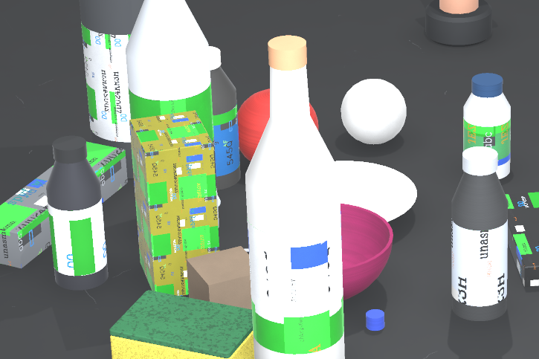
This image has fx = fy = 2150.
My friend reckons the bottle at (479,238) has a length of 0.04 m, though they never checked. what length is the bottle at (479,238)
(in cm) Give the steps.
Distance ≈ 185.8 cm
Edge pixels: (479, 146), (479, 320)
Size in the image = 320 - 146 = 174 px
Physical size = distance × size in the image / focal length = 185.8 × 174 / 2150 = 15.0 cm
